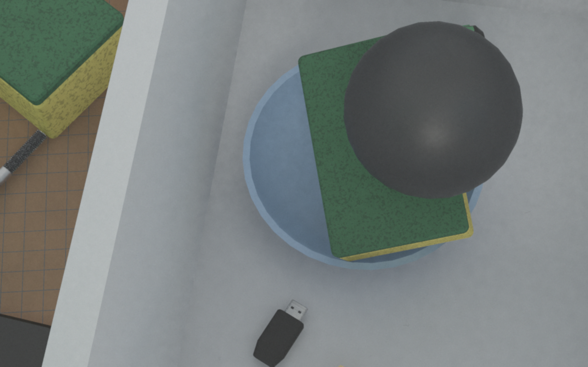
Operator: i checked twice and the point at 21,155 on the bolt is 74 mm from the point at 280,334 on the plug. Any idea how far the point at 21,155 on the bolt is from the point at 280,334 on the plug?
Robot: 74 mm
